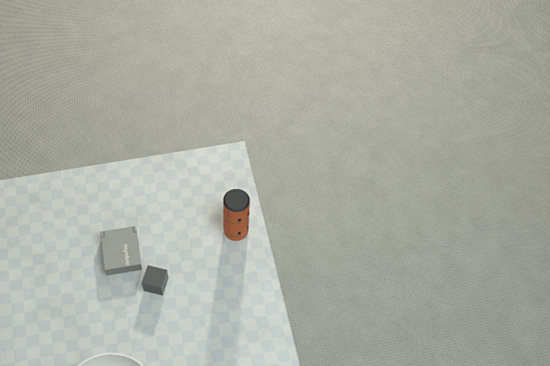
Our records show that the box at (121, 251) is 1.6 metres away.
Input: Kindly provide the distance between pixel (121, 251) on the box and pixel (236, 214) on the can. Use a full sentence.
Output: As the crow flies, pixel (121, 251) on the box to pixel (236, 214) on the can is 0.27 metres.
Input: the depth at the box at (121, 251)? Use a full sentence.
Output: The box at (121, 251) sits 1.6 metres from the camera.
